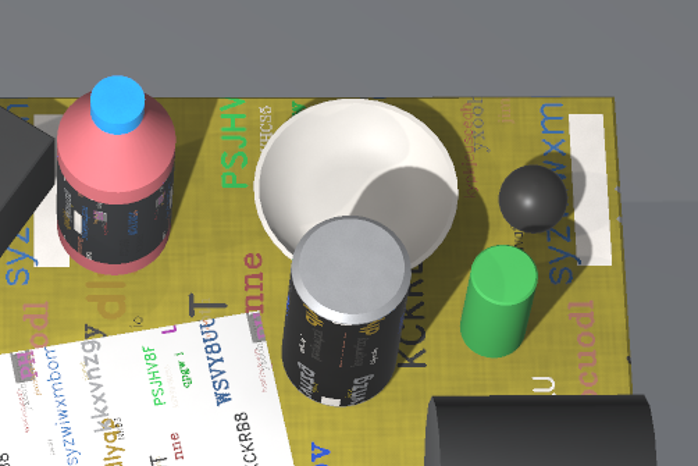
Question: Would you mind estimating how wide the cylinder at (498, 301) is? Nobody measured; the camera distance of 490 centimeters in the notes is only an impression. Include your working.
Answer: Depth ≈ 249.9 cm
Edge pixels: (467, 293), (530, 308)
Size in pixels = √((530 − 467)² + (308 − 293)²) = 65 px
Focal length ≈ 4450 px
True size = depth × size in pixels / focal length = 249.9 × 65 / 4450 = 3.7 cm
